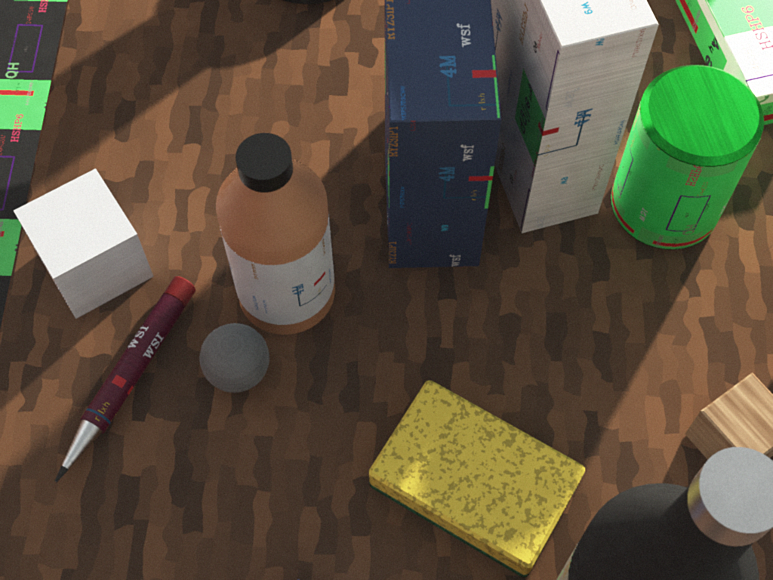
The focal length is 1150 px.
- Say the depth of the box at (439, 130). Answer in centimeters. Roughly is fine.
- Looks like 62 centimetres.
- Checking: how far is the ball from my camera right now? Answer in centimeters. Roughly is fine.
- I'd say 69 centimetres.
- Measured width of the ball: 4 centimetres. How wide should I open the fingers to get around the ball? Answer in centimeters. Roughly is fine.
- Using the given value, 4 centimetres.
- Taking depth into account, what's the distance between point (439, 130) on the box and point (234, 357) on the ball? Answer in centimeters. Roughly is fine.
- 18 centimetres
